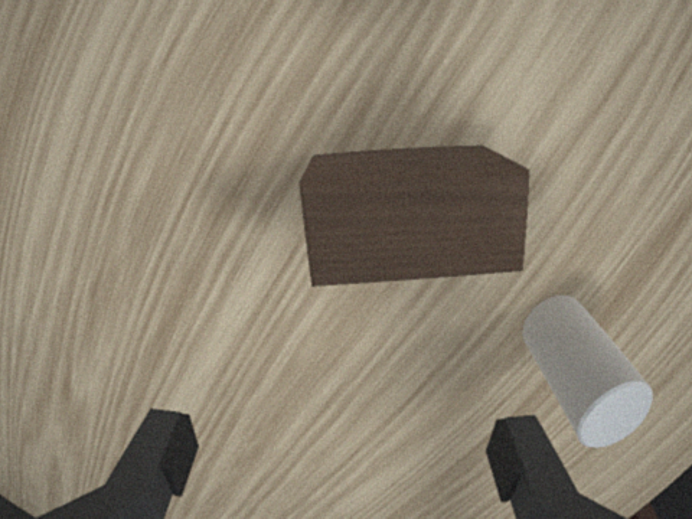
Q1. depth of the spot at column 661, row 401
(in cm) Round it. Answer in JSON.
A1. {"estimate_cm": 24}

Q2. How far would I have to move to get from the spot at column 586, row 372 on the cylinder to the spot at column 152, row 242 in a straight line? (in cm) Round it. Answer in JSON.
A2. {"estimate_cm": 21}

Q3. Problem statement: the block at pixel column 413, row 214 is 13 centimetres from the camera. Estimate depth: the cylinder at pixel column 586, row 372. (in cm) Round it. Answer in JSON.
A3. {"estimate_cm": 15}

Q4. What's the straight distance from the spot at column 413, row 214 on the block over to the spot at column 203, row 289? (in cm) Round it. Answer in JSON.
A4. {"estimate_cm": 12}

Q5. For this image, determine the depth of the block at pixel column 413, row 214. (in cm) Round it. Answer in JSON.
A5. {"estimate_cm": 13}

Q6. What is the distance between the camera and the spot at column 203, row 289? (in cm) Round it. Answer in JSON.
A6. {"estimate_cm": 20}

